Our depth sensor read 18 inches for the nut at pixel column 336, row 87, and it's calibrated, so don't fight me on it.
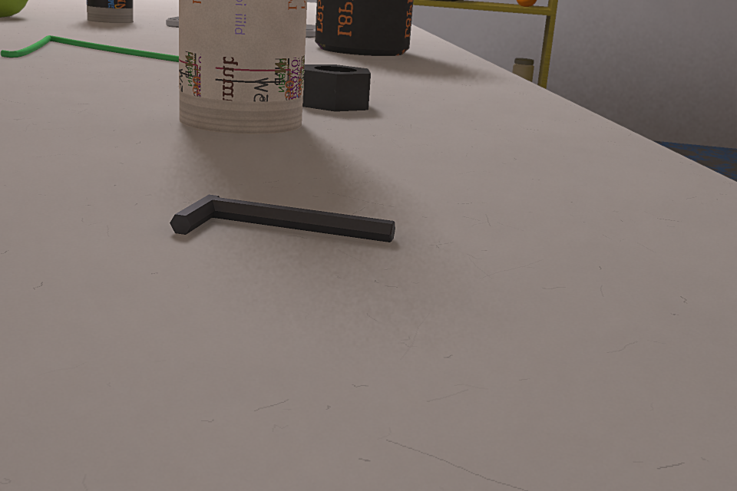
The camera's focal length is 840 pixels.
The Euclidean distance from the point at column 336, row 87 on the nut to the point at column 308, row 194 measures 6.9 inches.
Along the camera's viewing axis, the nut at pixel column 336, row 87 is 18 inches out.
